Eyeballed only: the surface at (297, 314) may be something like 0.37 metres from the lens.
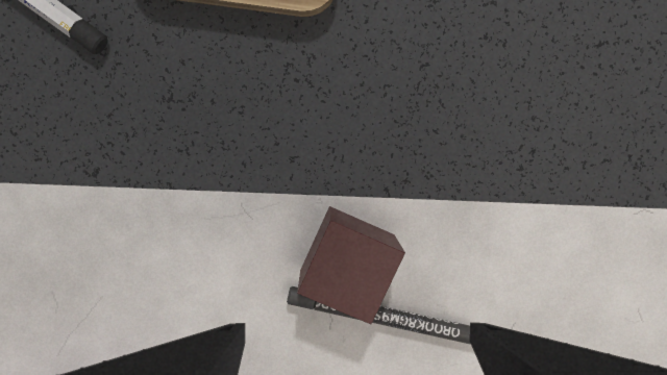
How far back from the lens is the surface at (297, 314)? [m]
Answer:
0.267
